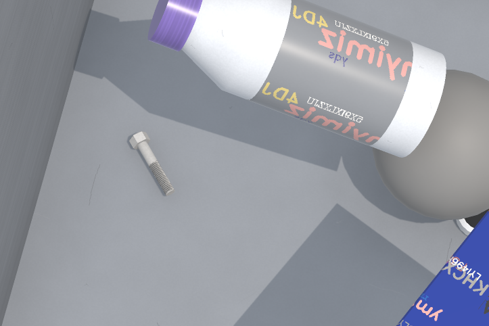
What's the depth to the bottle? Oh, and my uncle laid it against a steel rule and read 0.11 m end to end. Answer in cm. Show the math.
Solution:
Actual size: about 11.0 cm (from the question)
Opposite edges: (158, 4), (435, 111)
Size in the image = sqrt((435 - 158)^2 + (111 - 4)^2) = 297 px
Focal length: about 1540 px
Distance from the camera = focal length * actual size / size in the image = 1540 * 11.0 / 297 = 57.0 cm
